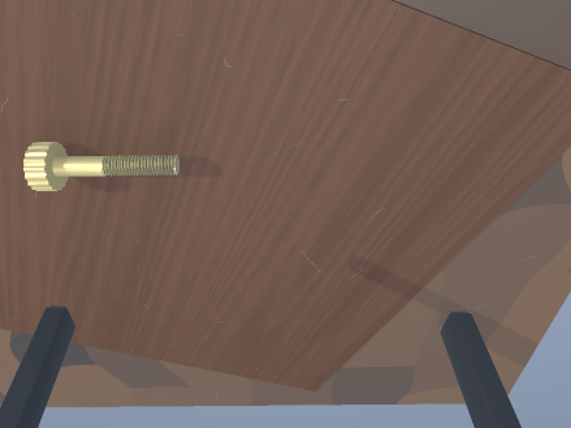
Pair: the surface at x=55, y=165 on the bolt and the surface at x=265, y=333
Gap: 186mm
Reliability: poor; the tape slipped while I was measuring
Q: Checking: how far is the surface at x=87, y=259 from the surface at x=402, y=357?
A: 201mm.
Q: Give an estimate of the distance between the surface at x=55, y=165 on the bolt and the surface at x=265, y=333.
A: 160mm.
